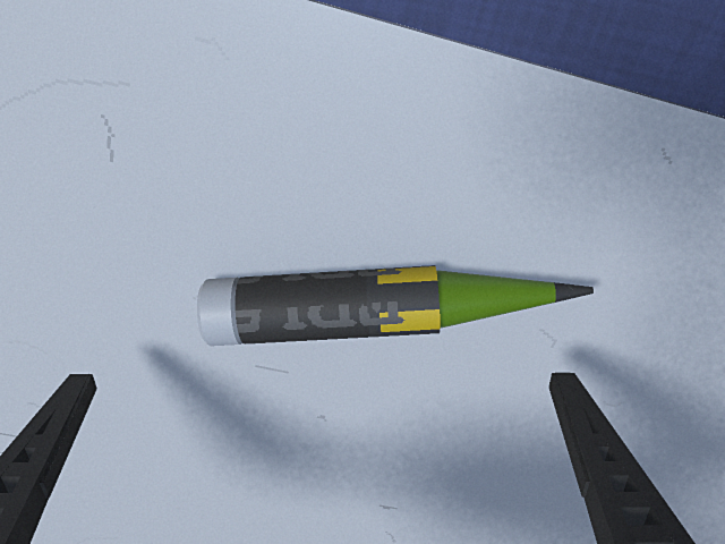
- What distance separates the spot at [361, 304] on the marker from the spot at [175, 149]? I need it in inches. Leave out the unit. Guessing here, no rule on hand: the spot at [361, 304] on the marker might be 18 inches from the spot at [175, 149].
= 2
